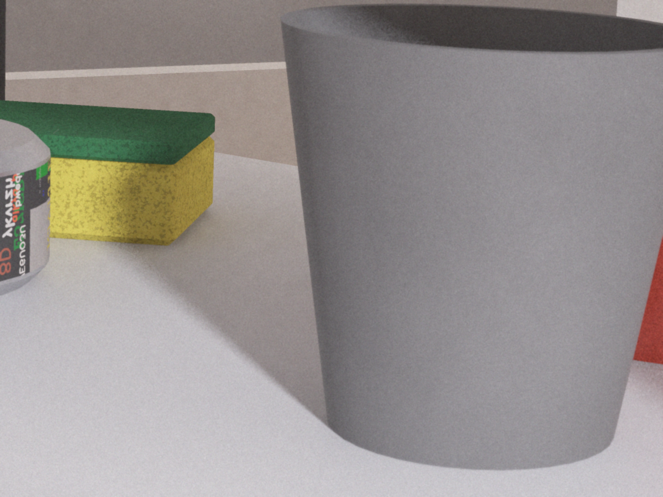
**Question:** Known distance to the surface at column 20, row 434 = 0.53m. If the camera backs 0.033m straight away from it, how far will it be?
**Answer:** 0.563m

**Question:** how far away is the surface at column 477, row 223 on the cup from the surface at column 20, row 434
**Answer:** About 0.132m

